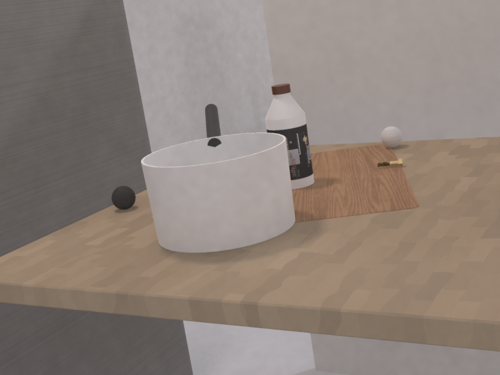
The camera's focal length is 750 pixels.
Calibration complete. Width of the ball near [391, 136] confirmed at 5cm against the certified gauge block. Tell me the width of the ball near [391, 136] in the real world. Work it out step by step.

Physical span = 5.0 cm (your figure)
No estimate is needed, so the answer is 5.0 cm.
